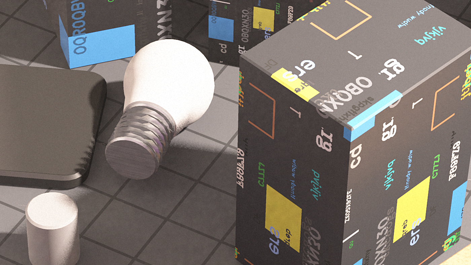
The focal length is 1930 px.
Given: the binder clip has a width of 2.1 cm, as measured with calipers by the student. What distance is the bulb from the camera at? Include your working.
True size ~ 3.6 cm
Edges: (124, 101), (196, 120)
Size in the image = sqrt((196 - 124)**2 + (120 - 101)**2) = 74 px
Depth = focal length * true size / size in the image = 1930 * 3.6 / 74 = 93.9 cm
